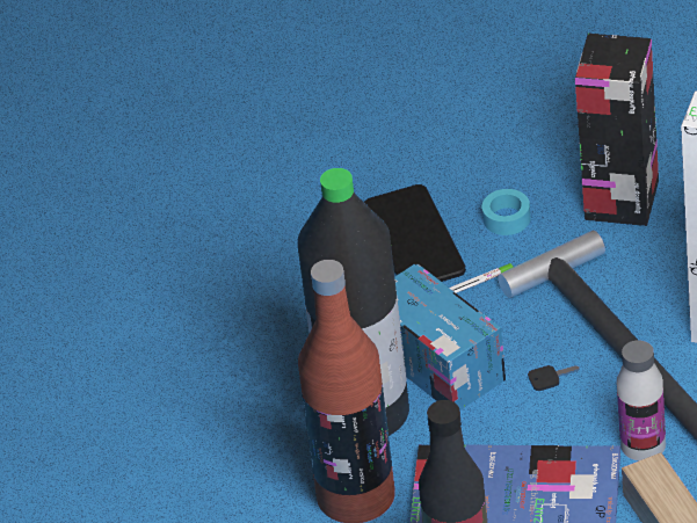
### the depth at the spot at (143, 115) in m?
4.53 metres

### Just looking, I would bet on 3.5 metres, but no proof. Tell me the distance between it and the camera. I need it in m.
4.53 metres

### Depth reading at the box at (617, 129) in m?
4.26 metres

